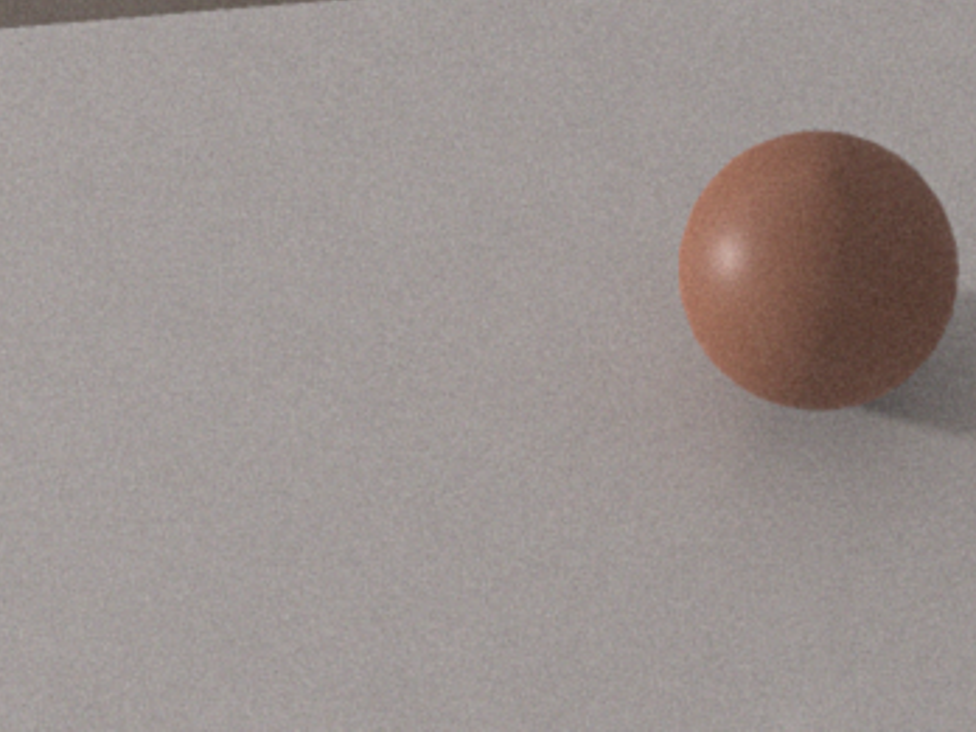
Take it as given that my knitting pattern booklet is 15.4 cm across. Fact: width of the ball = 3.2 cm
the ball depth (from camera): 52.3 cm
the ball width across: 3.2 cm
